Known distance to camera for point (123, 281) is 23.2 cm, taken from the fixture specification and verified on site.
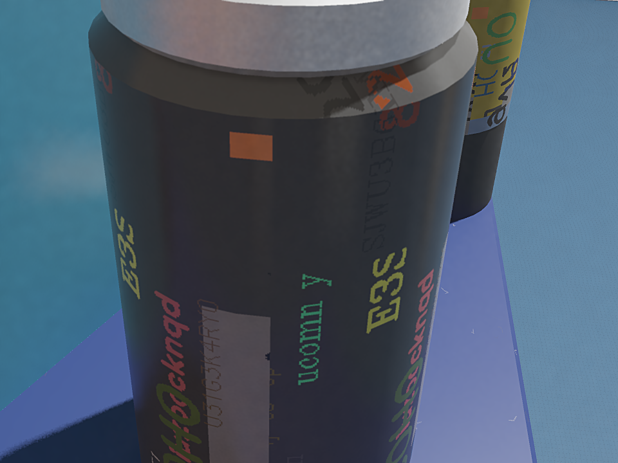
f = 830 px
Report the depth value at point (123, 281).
23.2 cm
